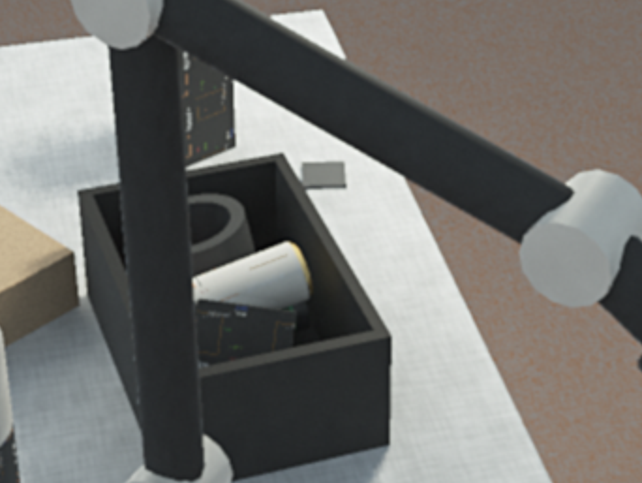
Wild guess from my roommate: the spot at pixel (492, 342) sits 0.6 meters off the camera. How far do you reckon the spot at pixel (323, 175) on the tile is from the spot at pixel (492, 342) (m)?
1.1
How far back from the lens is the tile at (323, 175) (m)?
2
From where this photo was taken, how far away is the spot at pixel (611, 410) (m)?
2.9
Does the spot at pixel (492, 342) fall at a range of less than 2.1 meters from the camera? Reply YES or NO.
NO
